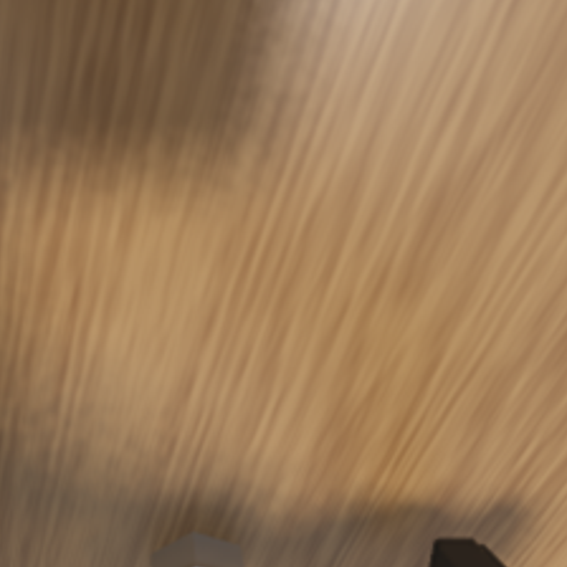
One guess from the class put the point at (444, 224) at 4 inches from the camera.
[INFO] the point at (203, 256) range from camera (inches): 3.6
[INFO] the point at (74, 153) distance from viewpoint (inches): 3.2
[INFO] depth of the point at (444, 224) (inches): 3.8
